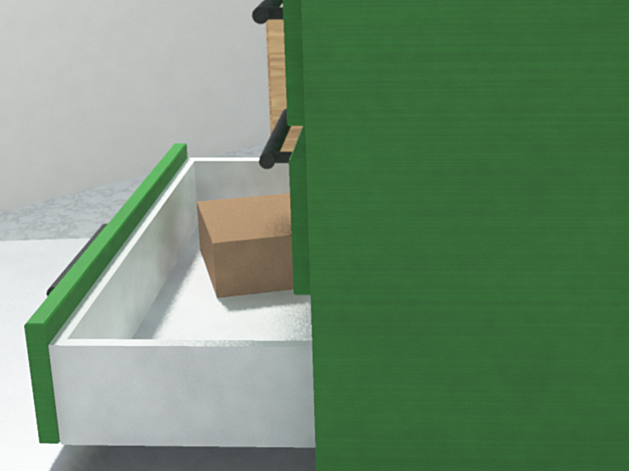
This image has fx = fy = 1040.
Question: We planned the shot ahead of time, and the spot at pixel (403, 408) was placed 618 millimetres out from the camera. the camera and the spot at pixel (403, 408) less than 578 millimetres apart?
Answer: Nope.

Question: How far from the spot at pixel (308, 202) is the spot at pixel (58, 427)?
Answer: I get 232 millimetres.

